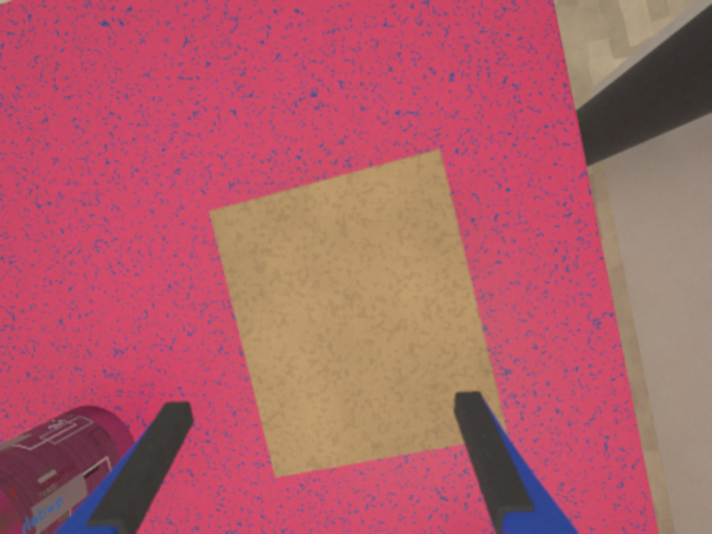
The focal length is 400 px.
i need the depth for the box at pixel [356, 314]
0.201 meters
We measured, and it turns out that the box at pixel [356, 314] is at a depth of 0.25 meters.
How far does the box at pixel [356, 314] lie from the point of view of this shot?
0.25 meters
